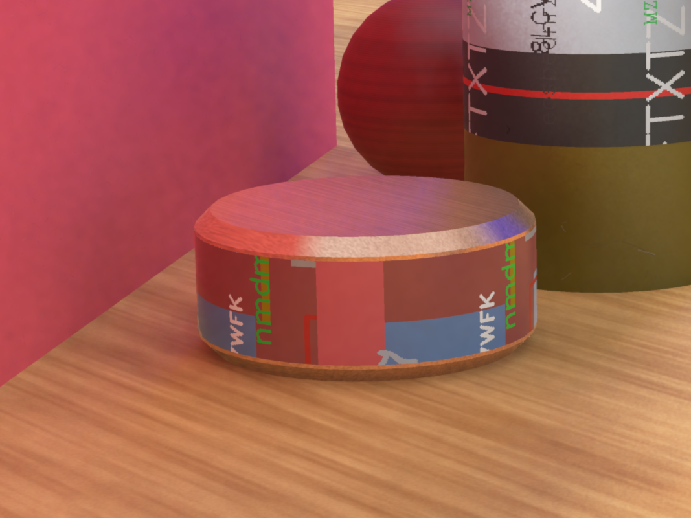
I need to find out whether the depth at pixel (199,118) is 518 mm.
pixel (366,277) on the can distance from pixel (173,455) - 71 mm
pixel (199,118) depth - 711 mm
